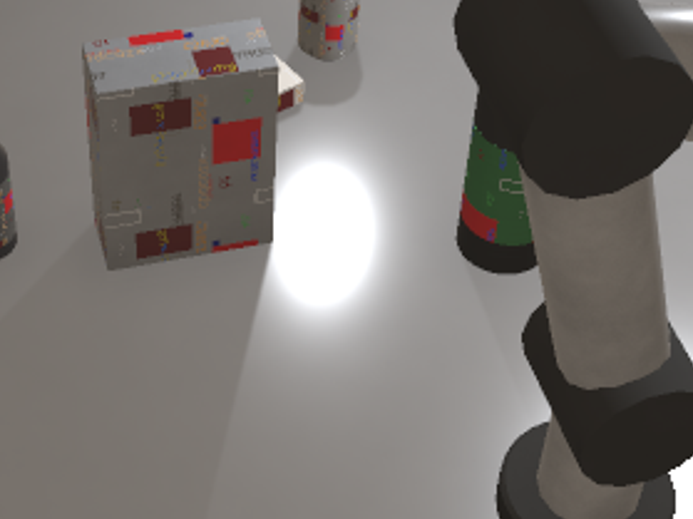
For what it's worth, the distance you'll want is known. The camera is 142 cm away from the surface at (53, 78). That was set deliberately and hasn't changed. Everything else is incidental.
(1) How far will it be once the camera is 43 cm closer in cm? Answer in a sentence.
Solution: It works out to 99 cm.
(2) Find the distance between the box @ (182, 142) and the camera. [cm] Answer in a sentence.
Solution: In camera coordinates, the box @ (182, 142) has a depth of 119 cm.
